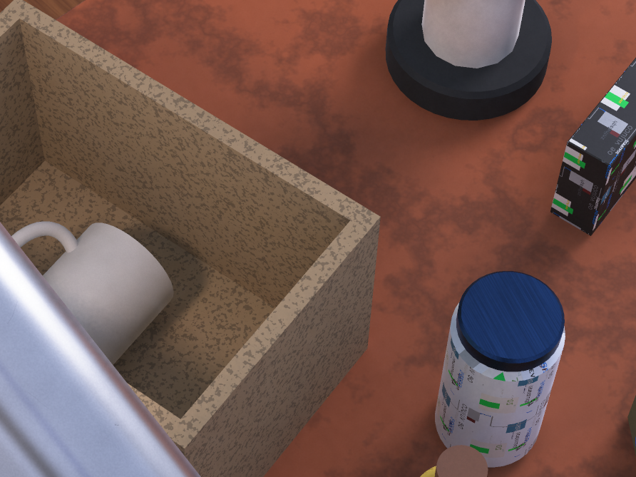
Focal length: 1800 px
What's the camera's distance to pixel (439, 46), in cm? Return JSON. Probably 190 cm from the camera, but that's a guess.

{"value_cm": 136.3}

